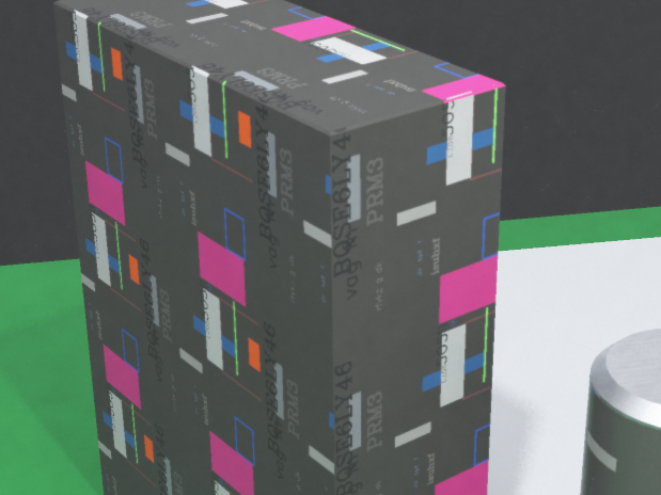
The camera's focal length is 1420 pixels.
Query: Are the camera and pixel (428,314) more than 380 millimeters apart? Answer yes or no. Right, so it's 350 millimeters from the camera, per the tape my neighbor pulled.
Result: no
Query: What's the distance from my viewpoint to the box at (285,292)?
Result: 345 millimeters
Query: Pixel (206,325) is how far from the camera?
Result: 384 millimeters
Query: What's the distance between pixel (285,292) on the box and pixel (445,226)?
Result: 42 millimeters
